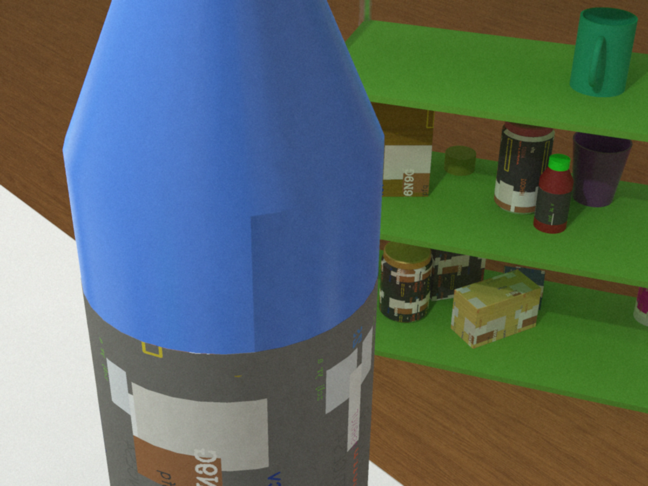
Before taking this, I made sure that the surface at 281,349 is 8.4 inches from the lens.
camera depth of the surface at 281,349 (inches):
8.4
